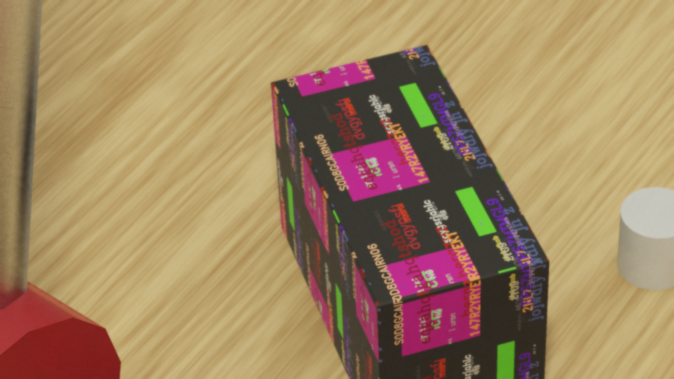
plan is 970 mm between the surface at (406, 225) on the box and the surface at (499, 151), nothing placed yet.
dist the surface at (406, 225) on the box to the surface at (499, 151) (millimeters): 148
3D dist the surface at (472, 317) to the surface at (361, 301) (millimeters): 39
